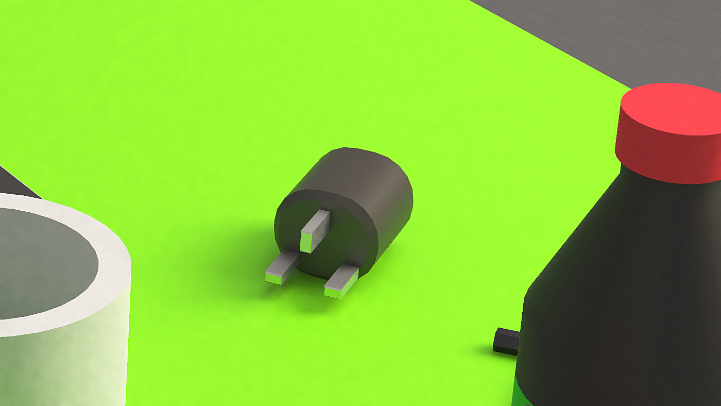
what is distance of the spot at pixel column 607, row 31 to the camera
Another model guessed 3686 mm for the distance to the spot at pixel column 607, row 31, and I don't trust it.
about 3337 mm

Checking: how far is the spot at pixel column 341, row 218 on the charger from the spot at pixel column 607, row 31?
about 2374 mm

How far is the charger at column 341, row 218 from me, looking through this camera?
about 990 mm

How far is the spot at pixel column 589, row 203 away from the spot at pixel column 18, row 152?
about 217 mm

